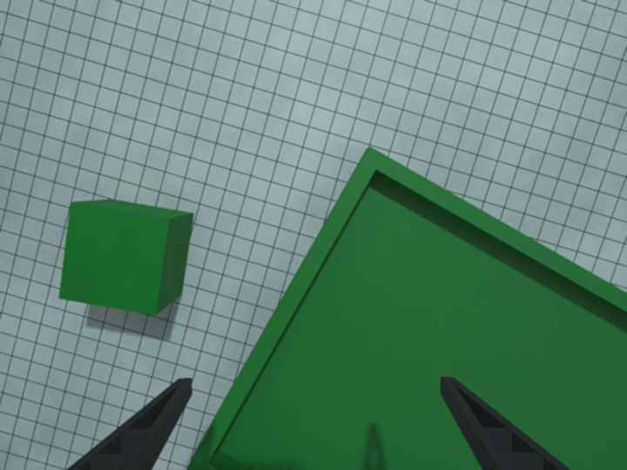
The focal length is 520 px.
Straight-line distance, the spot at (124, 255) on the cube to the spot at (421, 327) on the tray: 13 cm.
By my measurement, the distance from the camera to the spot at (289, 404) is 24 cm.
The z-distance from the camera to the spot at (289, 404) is 24 cm.
